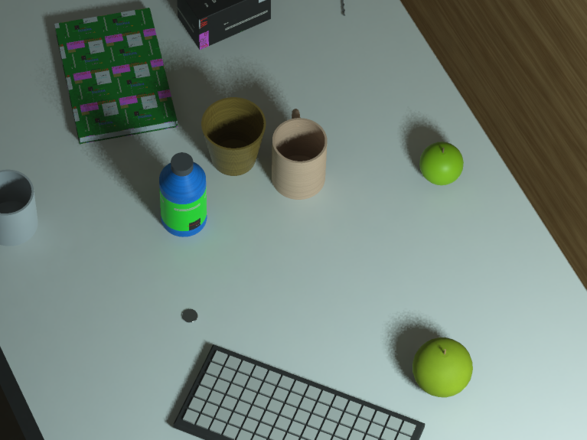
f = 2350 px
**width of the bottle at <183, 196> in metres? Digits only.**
0.06

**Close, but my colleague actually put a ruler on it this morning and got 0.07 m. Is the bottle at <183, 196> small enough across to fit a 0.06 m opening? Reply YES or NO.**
NO

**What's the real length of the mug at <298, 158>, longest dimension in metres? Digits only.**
0.13

